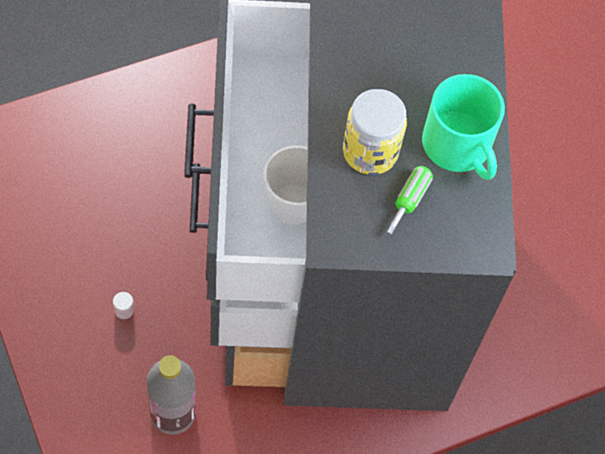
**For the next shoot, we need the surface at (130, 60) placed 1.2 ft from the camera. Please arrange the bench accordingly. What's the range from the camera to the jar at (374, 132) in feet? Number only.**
5.5

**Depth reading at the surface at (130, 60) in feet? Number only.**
10.7

